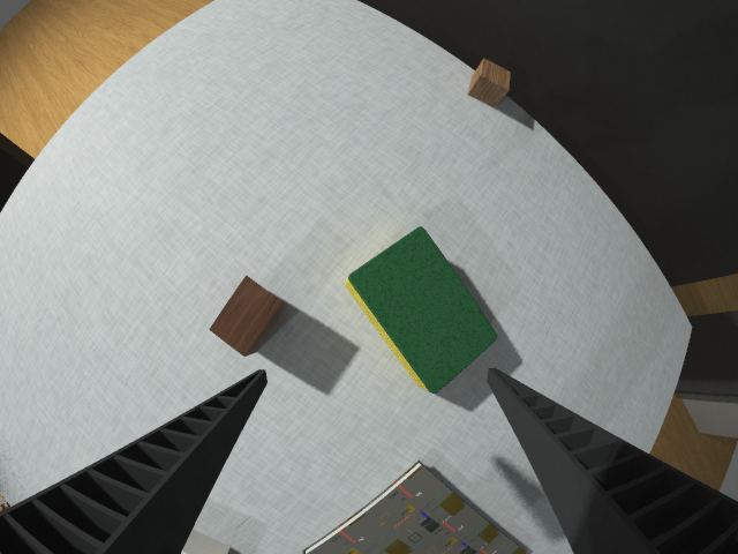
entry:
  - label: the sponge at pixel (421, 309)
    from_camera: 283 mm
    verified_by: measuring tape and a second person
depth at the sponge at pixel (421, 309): 283 mm
